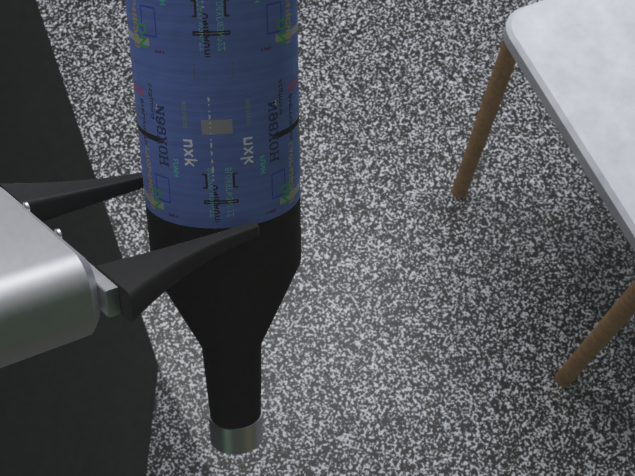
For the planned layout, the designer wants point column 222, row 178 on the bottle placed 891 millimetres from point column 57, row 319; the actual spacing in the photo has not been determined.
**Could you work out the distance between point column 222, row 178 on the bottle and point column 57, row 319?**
About 99 millimetres

